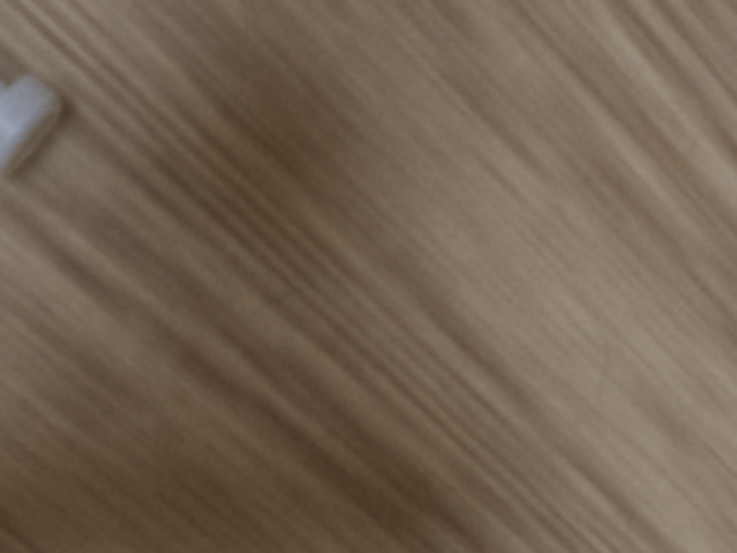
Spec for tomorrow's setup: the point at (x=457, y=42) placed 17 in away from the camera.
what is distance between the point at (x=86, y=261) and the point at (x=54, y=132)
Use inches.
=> 0.8 in
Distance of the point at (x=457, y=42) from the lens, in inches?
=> 5 in
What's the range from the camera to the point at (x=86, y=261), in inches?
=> 4.7 in
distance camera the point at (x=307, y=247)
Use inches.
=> 5 in
